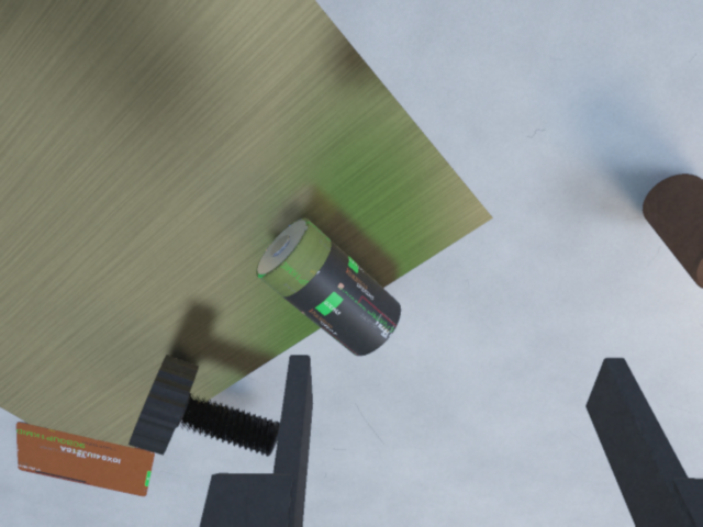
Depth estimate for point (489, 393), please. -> 30.8 cm
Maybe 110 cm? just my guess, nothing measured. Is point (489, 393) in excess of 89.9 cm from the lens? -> no
